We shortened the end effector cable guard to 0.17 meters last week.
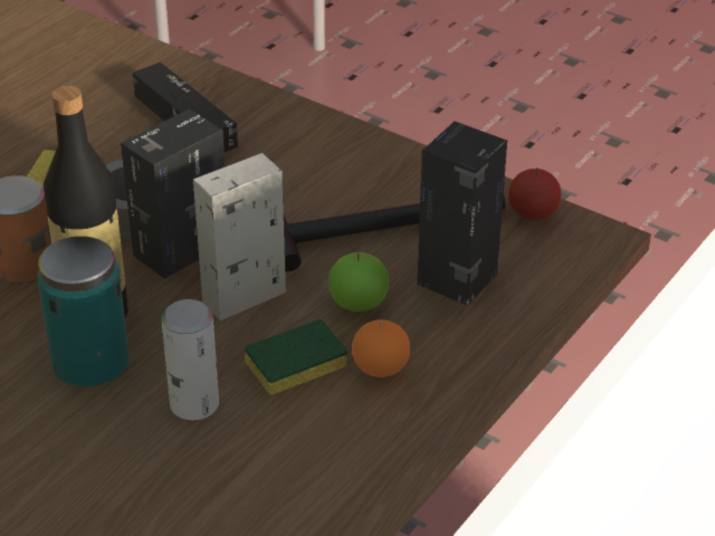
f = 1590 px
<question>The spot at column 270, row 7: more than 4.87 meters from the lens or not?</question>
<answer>No</answer>
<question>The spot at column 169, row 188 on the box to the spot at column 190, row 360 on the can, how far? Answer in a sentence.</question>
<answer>The 3D distance between the spot at column 169, row 188 on the box and the spot at column 190, row 360 on the can comes to 0.26 meters.</answer>
